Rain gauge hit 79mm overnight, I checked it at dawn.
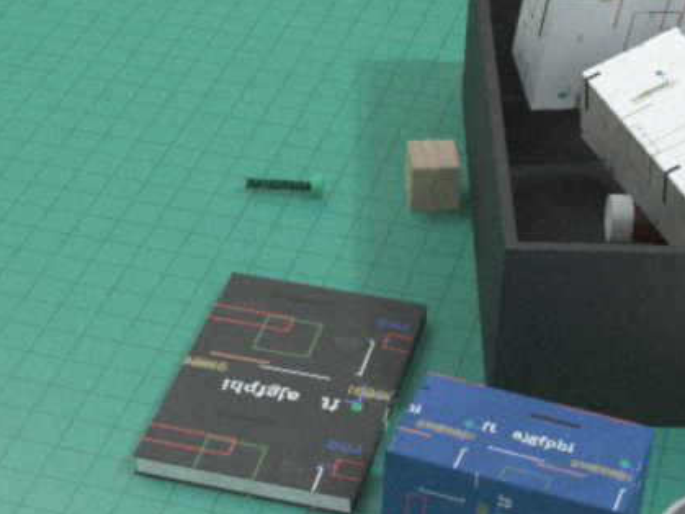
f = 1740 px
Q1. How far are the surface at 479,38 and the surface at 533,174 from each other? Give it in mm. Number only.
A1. 116

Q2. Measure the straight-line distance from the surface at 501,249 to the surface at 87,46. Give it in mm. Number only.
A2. 524

